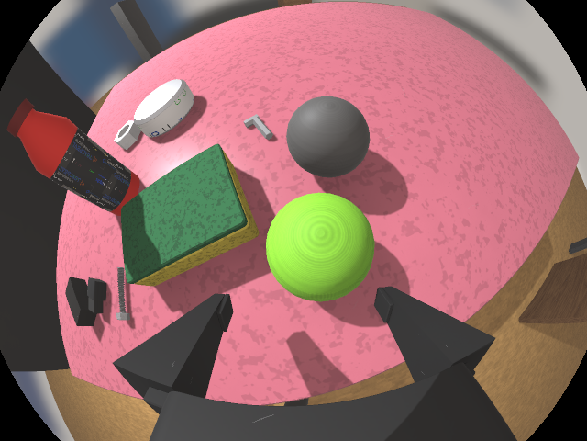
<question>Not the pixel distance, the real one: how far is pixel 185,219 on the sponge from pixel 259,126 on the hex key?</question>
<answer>Between pixel 185,219 on the sponge and pixel 259,126 on the hex key, the distance is 106 millimeters.</answer>
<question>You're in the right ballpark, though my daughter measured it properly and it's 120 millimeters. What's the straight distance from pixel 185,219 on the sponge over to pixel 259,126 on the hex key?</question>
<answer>The straight-line distance between pixel 185,219 on the sponge and pixel 259,126 on the hex key is 120 millimeters.</answer>
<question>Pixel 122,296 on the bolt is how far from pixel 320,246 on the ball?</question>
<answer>As the crow flies, pixel 320,246 on the ball to pixel 122,296 on the bolt is 216 millimeters.</answer>
